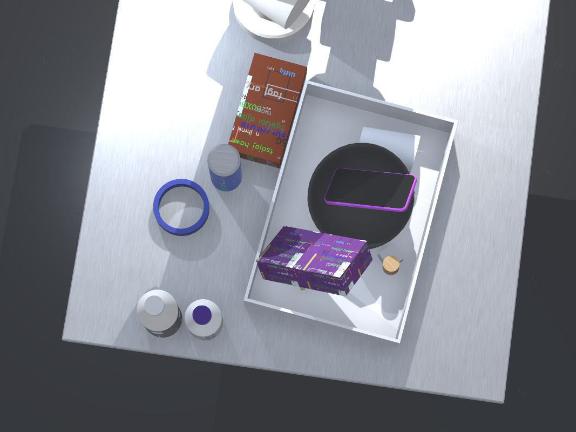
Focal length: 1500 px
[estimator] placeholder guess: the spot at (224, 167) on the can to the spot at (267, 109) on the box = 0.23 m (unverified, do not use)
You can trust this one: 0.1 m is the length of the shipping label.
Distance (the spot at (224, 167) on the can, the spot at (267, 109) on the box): 0.17 m
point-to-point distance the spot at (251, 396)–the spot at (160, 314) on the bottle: 1 m
